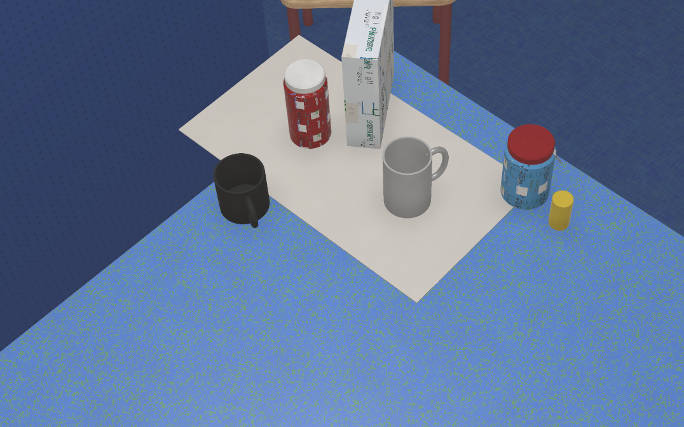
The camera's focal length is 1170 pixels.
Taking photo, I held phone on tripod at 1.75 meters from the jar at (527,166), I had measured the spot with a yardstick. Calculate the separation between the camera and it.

1.75 meters

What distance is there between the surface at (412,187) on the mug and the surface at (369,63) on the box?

0.2 meters

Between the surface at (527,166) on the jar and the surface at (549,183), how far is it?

0.07 meters

